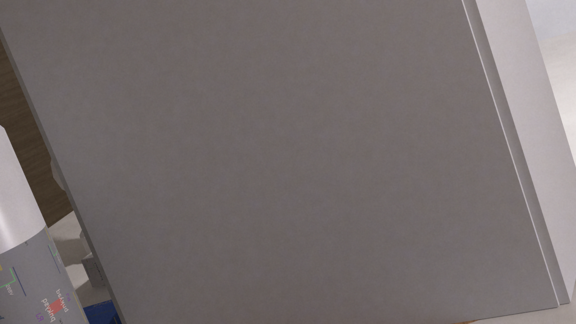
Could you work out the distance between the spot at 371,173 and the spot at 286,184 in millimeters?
65 mm.
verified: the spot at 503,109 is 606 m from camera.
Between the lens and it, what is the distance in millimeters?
Roughly 606 mm. The 606 m figure must have the wrong number or unit.
